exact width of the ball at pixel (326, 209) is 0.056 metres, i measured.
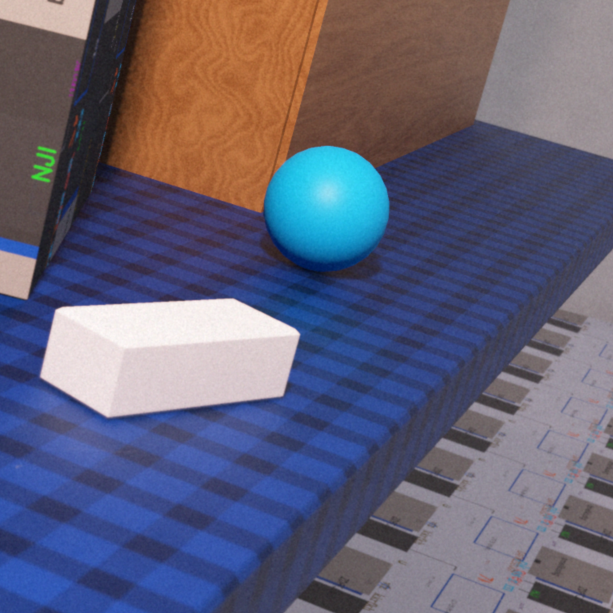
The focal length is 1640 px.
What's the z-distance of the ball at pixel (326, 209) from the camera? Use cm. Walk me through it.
True size = 5.6 cm, as given
Edges: (264, 208), (388, 208)
Size in the image = 388 - 264 = 124 px
Distance = focal length × true size / size in the image = 1640 × 5.6 / 124 = 74.1 cm
